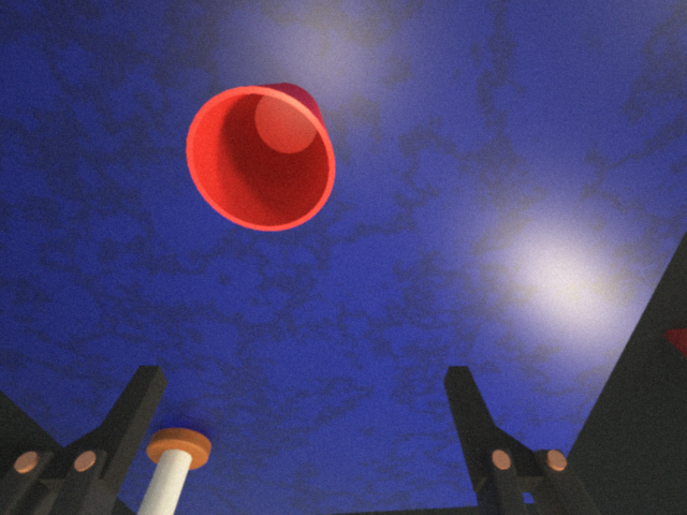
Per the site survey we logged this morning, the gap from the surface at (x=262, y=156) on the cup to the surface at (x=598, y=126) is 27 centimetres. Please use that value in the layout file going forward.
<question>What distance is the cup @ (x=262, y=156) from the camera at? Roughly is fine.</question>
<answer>26 centimetres</answer>
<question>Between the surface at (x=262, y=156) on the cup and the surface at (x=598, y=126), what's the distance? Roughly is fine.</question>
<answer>27 centimetres</answer>
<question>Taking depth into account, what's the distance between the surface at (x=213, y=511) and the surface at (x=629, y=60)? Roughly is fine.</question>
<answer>92 centimetres</answer>
